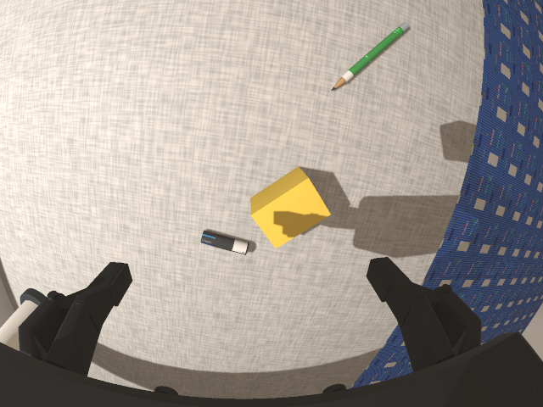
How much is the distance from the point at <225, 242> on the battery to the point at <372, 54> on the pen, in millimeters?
242 mm

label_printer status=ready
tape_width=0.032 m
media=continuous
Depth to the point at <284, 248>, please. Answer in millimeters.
281 mm

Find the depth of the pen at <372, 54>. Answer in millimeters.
209 mm

